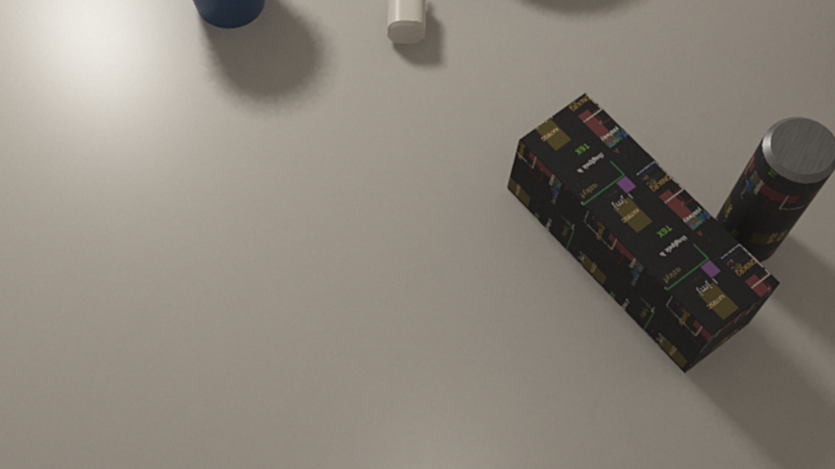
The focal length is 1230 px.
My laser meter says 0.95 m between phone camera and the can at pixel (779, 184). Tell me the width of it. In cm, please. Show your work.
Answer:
Distance from the camera = 95.0 cm (as stated)
Endpoints: (748, 162), (808, 205)
Apparent span = sqrt((808 - 748)**2 + (205 - 162)**2) = 74 px
Real span = distance from the camera * apparent span / focal length = 95.0 * 74 / 1230 = 5.7 cm
